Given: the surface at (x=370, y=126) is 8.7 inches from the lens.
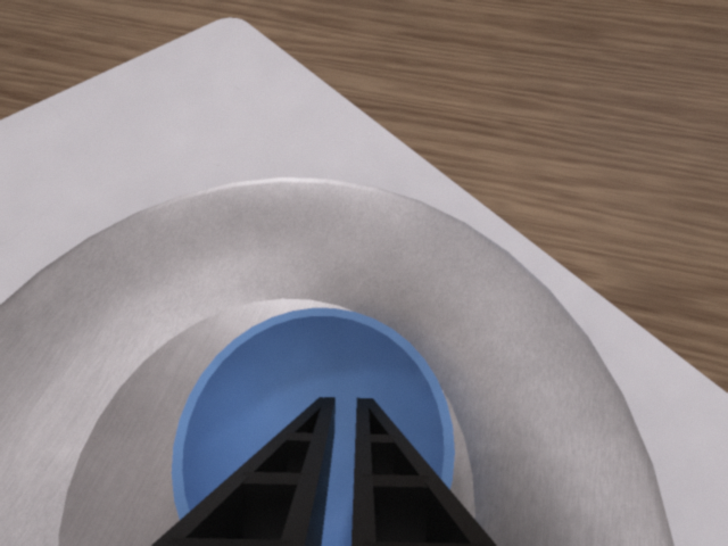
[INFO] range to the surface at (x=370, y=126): 8.7 inches.
